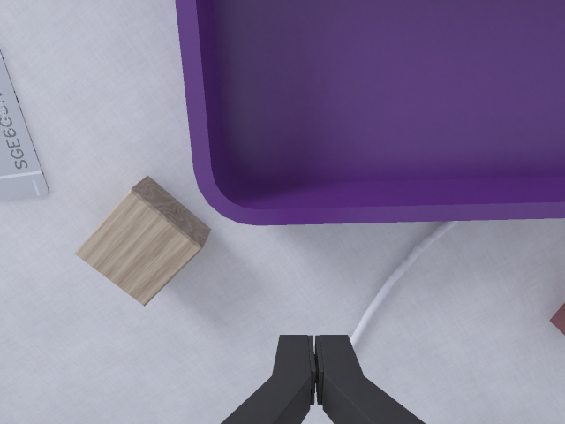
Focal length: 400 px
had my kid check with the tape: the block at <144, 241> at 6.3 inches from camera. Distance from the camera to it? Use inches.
6.3 inches from the camera.
